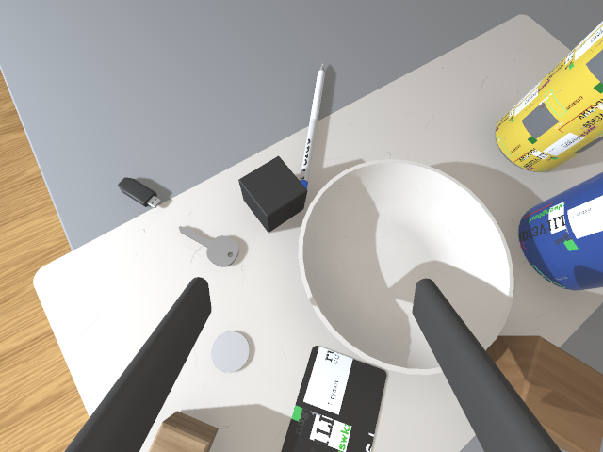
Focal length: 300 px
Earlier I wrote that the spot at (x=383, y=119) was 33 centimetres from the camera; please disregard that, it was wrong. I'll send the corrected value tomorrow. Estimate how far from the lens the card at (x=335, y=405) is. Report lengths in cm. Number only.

19.5

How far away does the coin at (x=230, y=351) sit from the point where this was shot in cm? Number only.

20

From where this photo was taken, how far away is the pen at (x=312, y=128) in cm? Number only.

26.2

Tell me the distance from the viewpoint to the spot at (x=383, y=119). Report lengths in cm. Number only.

28.1

